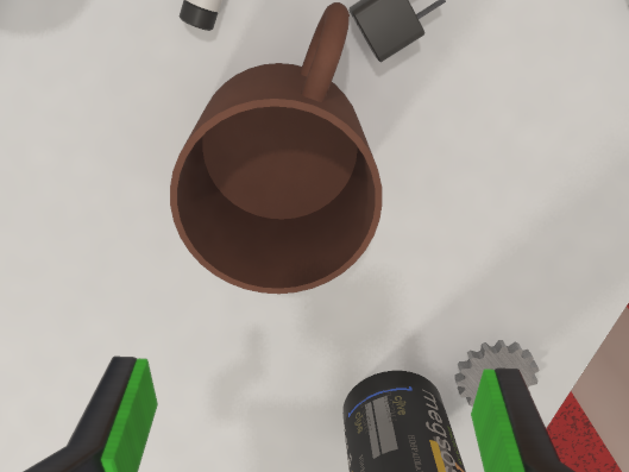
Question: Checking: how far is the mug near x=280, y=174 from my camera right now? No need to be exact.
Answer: About 31 centimeters

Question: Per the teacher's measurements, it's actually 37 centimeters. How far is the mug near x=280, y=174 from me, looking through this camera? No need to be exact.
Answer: 37 centimeters

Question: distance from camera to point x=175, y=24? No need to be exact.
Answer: About 33 centimeters

